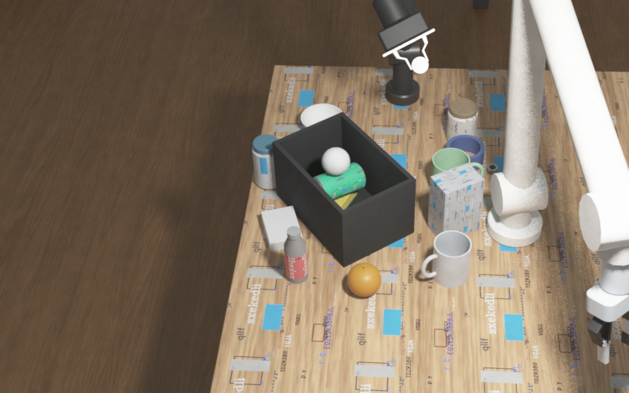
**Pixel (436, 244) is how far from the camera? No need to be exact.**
2.2 m.

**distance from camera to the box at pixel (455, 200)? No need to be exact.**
2.3 m.

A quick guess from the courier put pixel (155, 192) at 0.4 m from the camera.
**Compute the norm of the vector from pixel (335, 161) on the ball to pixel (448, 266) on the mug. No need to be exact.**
0.4 m.

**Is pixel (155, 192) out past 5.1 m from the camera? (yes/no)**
No.

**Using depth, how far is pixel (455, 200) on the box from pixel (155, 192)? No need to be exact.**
1.5 m.

